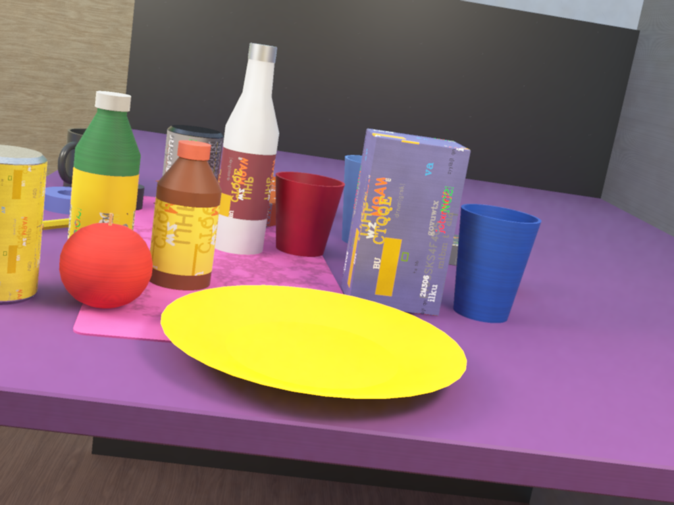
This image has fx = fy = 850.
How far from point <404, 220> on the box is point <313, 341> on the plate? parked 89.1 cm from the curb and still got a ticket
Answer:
17.3 cm
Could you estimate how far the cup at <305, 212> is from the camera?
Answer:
97.1 cm
